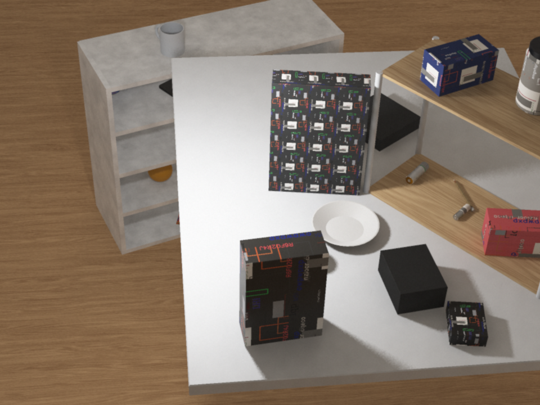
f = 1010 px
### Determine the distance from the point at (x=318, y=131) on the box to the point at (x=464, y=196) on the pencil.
0.37 metres

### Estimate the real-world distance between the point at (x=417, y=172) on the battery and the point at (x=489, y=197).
0.17 metres

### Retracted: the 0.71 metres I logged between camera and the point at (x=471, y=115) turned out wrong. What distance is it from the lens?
1.96 metres

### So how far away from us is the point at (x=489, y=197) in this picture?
2.26 metres

